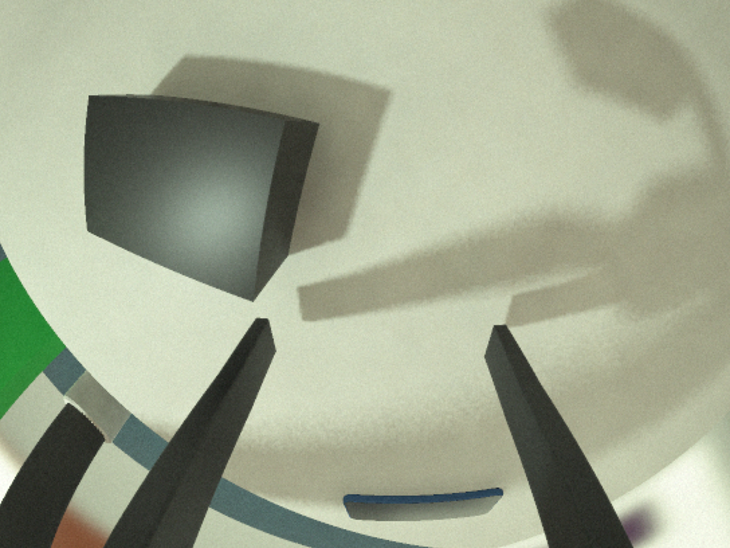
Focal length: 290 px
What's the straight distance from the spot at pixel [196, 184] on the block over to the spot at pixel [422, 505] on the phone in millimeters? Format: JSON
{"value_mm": 287}
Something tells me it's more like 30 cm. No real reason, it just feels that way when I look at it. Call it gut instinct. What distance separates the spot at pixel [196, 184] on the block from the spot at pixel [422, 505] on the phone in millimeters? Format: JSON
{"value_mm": 287}
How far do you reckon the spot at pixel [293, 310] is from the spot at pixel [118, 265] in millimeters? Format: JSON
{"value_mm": 107}
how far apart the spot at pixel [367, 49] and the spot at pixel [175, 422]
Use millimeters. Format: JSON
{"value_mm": 282}
